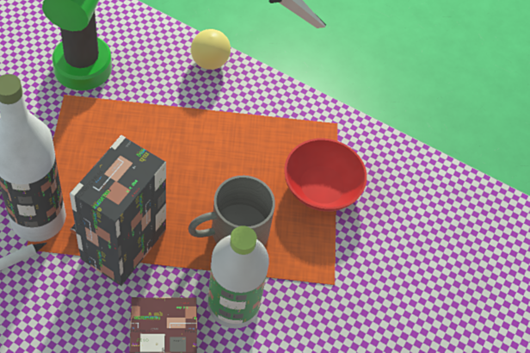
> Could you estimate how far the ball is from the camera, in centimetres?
about 135.5 centimetres
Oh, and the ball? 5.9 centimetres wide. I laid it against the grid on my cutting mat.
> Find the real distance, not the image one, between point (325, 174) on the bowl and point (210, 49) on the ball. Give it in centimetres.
about 25.5 centimetres
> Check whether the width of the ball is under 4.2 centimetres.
no
